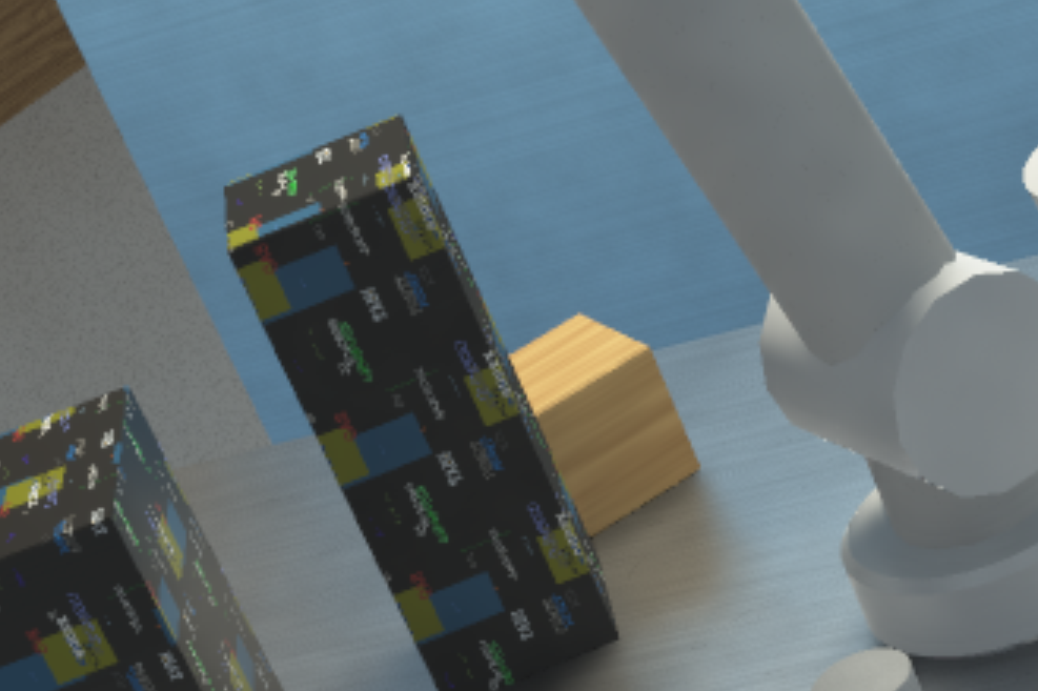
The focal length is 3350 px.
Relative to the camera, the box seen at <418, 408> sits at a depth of 1.23 m.
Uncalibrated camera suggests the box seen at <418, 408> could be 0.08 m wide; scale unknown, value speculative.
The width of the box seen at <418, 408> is 0.07 m.
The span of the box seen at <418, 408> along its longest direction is 0.21 m.
